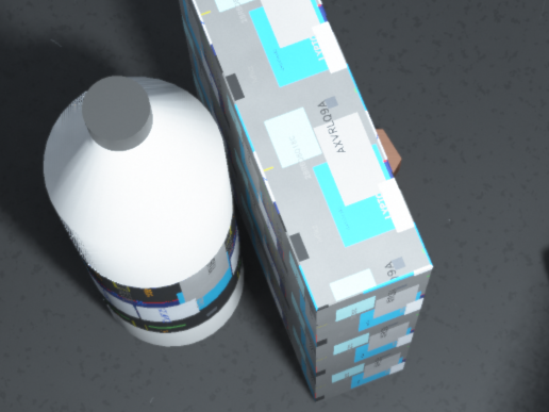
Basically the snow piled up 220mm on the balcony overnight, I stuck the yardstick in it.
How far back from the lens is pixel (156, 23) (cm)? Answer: ~107.5 cm.
